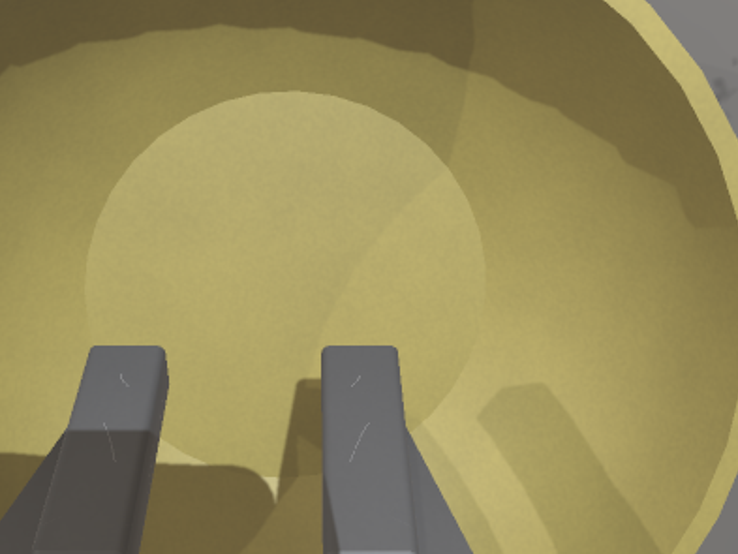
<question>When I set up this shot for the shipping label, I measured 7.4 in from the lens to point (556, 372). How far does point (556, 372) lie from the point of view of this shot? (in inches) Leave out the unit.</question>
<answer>7.4</answer>
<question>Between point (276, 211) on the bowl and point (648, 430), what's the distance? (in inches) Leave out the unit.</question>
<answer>3.1</answer>
